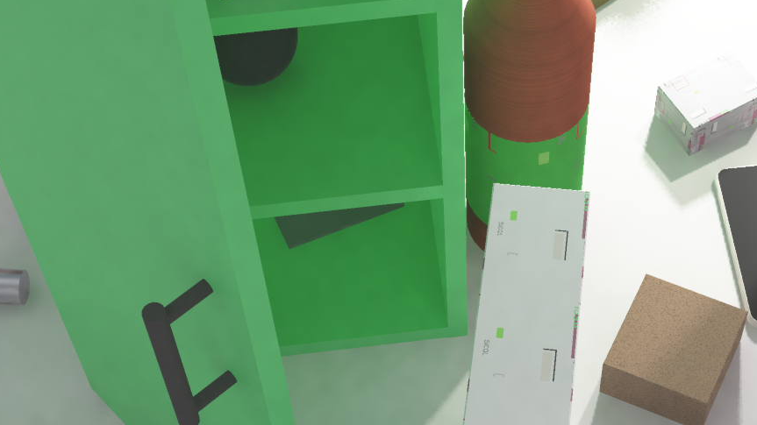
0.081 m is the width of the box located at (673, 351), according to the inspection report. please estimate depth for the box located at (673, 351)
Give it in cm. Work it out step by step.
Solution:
Actual size: about 8.1 cm (given)
Edge pixels: (620, 330), (726, 372)
Size in pixels = sqrt((726 - 620)^2 + (372 - 330)^2) = 114 px
Focal length: about 1650 px
Distance = focal length * actual size / size in pixels = 1650 * 8.1 / 114 = 117.2 cm
